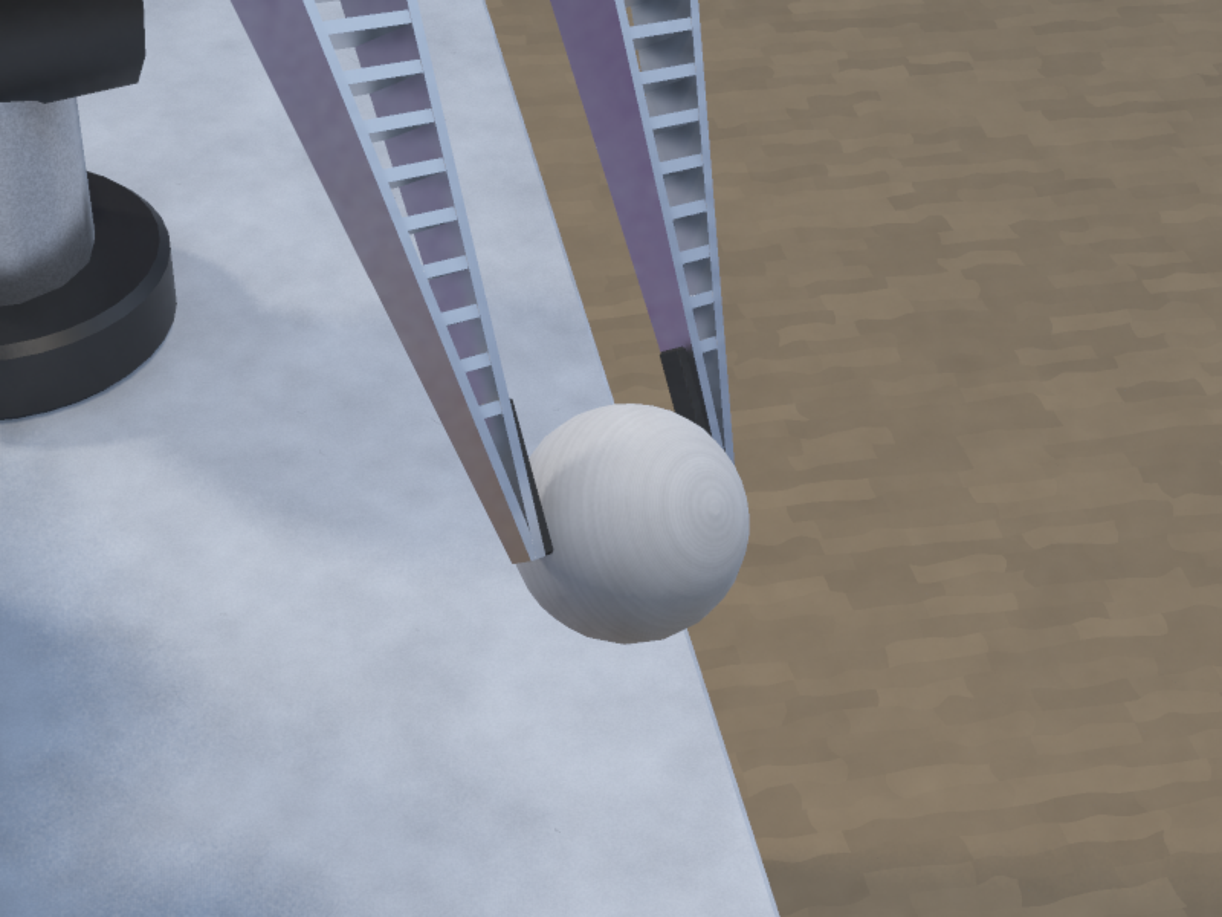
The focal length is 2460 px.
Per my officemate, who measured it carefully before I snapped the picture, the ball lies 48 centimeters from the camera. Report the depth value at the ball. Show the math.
Depth = 48.0 cm (as stated)
No estimate is needed, so the answer is 48.0 cm.
